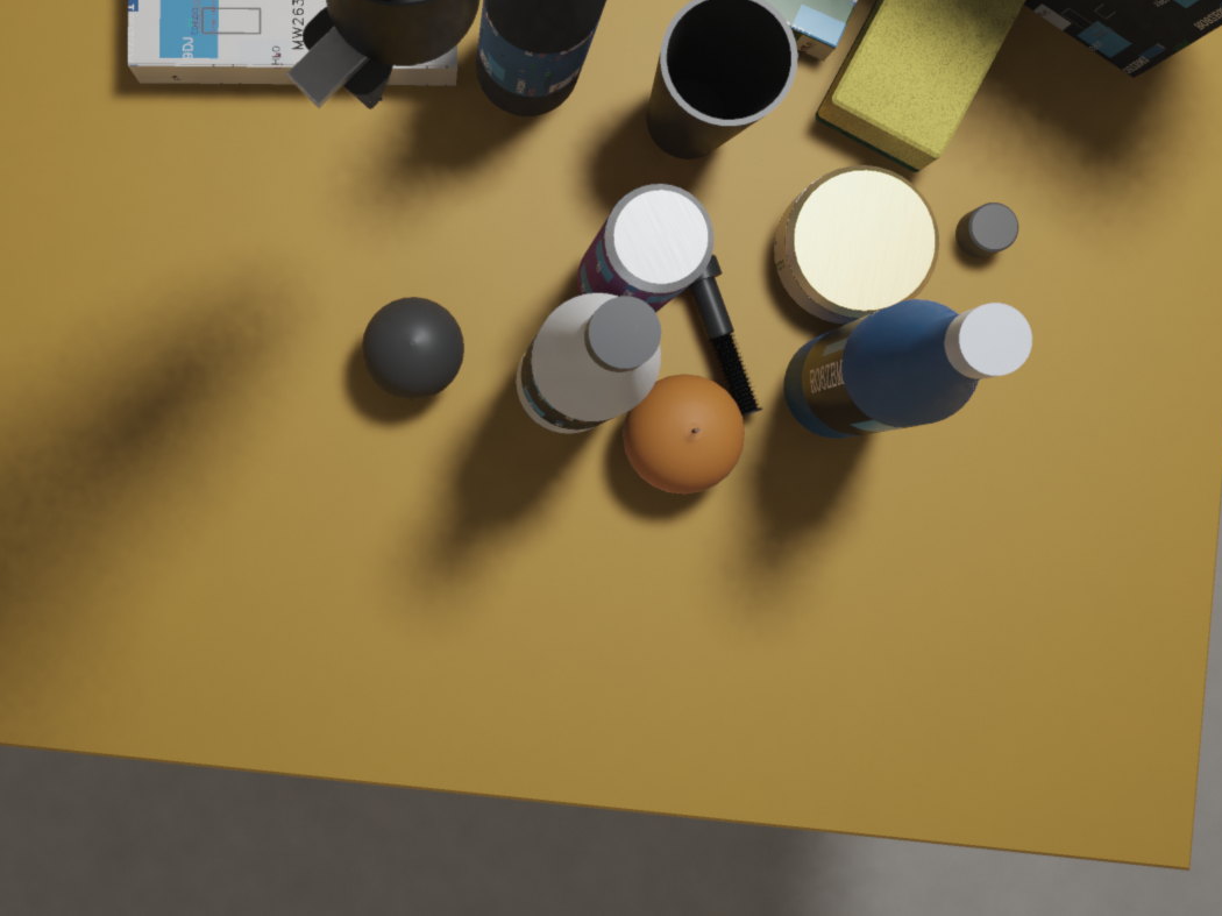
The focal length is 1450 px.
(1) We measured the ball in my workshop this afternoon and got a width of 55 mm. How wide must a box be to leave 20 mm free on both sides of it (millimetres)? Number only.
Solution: 95
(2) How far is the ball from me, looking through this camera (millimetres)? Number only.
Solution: 778
